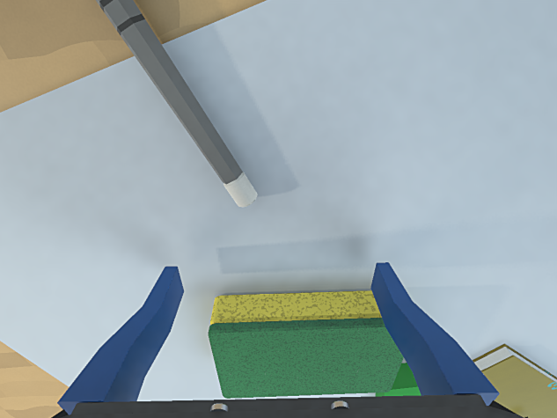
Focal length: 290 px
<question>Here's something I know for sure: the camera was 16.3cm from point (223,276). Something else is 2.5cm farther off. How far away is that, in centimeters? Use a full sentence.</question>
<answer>That would be 18.8cm.</answer>
